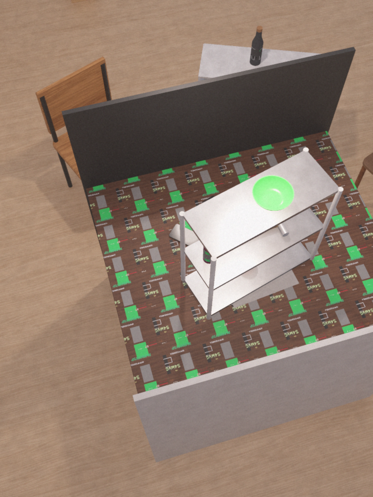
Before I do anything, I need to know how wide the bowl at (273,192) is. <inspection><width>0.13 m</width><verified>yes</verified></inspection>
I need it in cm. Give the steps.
Real size = 13.0 cm (as stated)
So the width is 13.0 cm.
